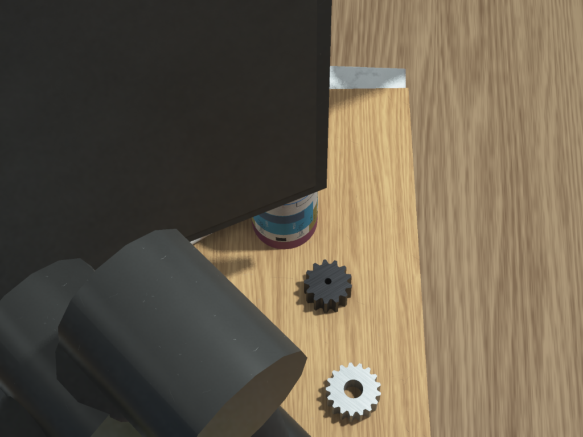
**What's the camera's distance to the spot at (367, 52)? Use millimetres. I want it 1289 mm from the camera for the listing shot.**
1707 mm

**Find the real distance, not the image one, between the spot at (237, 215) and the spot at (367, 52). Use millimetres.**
1011 mm

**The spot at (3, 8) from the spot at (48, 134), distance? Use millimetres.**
106 mm

